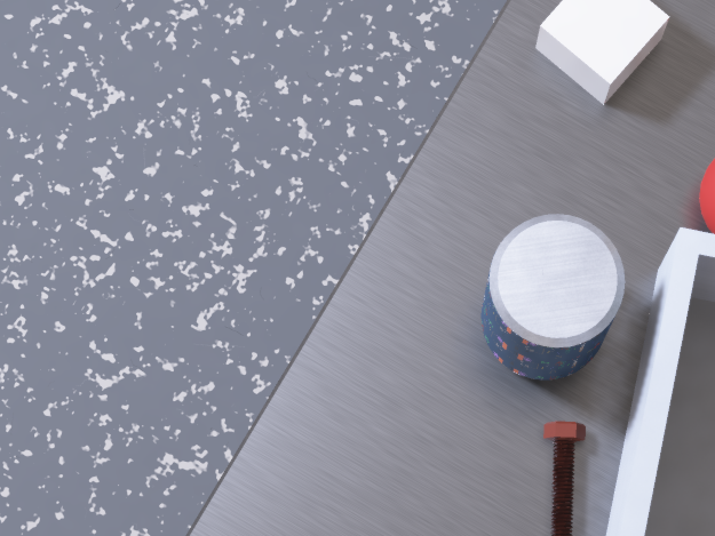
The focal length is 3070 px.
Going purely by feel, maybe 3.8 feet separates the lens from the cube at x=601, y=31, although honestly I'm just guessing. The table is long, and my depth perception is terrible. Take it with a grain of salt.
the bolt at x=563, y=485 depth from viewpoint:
5.2 feet.
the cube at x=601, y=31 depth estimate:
5.2 feet.
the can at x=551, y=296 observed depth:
4.9 feet.
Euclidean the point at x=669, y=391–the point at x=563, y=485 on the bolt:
0.4 feet.
